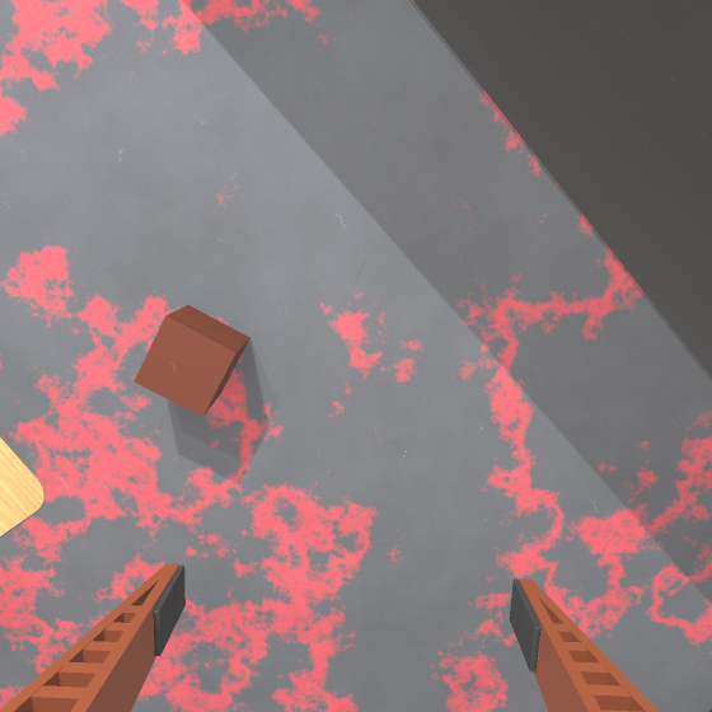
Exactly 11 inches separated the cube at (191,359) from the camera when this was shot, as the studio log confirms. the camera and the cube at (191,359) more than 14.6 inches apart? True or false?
False
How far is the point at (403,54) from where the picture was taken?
11.1 inches
